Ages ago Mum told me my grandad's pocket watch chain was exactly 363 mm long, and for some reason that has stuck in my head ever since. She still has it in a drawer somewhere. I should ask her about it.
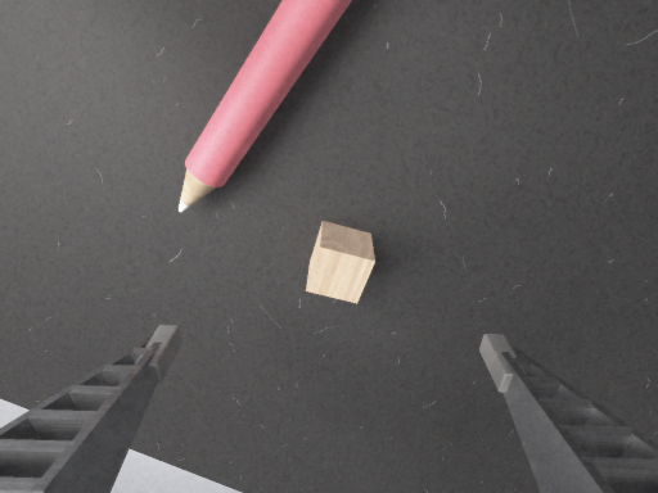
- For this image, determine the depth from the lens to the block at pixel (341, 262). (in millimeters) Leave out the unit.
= 149
